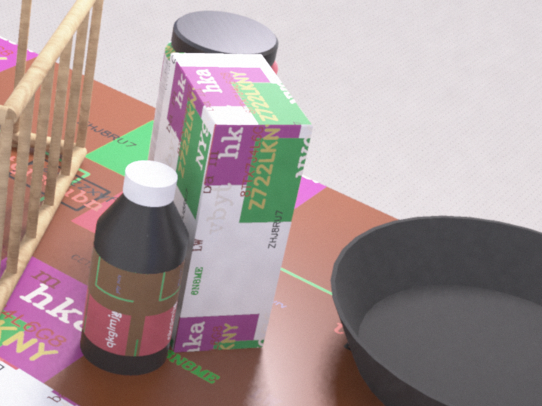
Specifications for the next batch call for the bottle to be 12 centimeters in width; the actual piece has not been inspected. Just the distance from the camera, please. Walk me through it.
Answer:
Actual size ≈ 5.4 cm
Edge pixels: (90, 260), (181, 275)
Size in pixels = √((181 - 90)² + (275 - 260)²) = 92 px
Focal length ≈ 1370 px
Distance from the camera = focal length × actual size / size in pixels = 1370 × 5.4 / 92 = 80.4 cm
